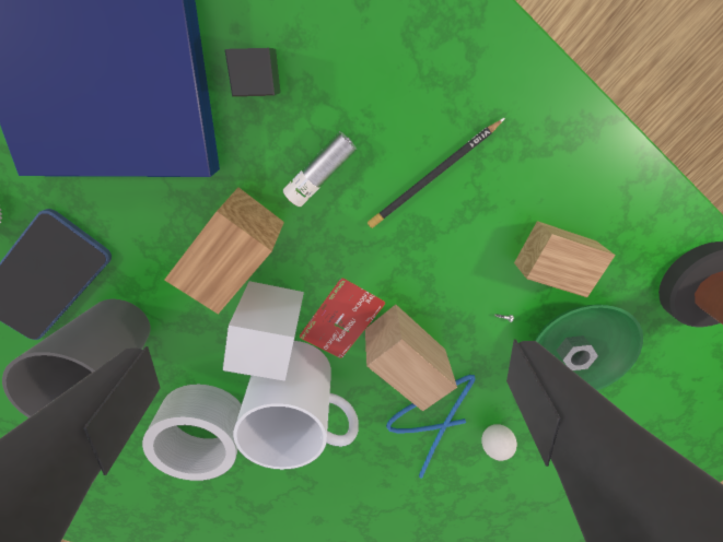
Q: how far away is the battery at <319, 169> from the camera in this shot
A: About 34.3 cm from the camera.
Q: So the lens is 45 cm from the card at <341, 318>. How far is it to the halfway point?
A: That comes to 22.5 cm.
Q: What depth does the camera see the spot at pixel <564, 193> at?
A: Depth: 39.2 cm.
